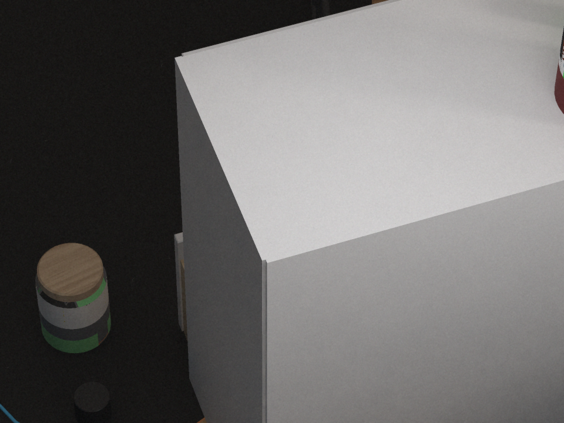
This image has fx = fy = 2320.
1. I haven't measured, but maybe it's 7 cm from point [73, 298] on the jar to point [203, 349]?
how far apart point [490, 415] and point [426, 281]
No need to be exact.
27 cm
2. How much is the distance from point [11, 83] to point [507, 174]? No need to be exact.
91 cm
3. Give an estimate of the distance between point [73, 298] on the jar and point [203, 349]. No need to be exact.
17 cm
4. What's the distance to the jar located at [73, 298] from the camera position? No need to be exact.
243 cm
